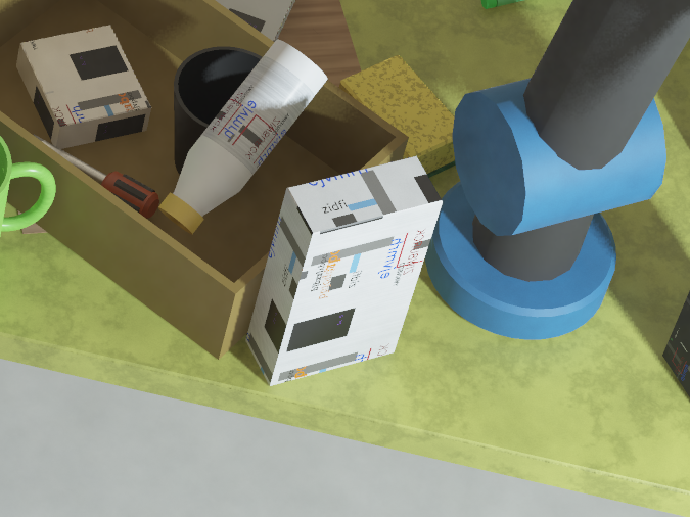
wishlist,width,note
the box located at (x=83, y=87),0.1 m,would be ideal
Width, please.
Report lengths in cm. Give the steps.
Distance from the camera: about 249.6 cm
Edge pixels: (31, 97), (135, 75)
Size in pixels = sqrt((135 - 31)^2 + (97 - 75)^2) = 106 px
Focal length: about 3450 px
True size = distance from the camera * size in pixels / focal length = 249.6 * 106 / 3450 = 7.7 cm
